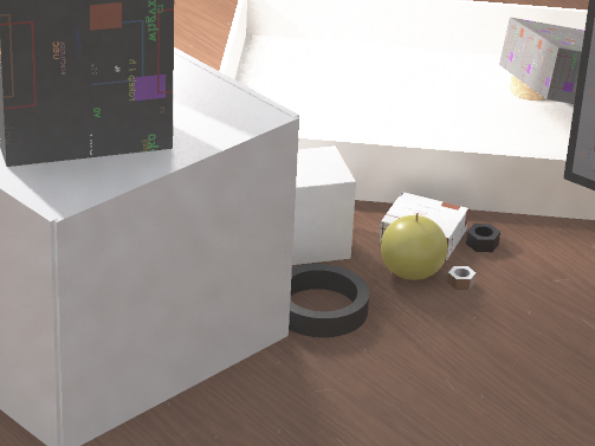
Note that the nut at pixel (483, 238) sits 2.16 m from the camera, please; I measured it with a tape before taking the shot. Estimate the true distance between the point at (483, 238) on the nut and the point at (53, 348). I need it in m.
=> 0.62 m
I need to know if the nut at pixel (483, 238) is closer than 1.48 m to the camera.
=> no
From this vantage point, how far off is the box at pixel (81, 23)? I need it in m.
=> 1.7 m
